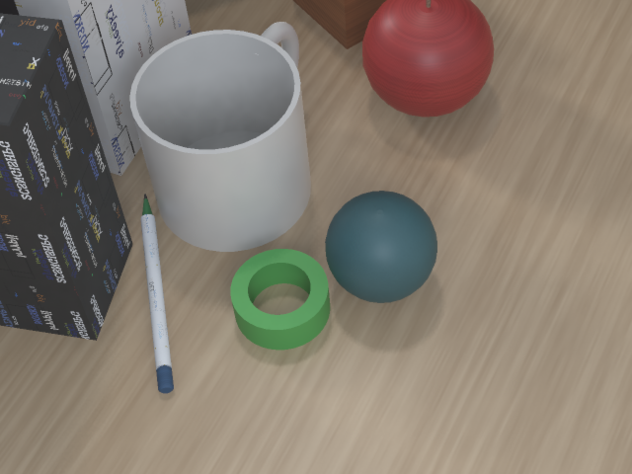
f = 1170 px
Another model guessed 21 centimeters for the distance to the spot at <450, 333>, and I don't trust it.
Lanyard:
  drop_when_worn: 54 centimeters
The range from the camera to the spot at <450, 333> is 59 centimeters.
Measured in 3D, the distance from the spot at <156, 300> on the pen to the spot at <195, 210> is 5 centimeters.
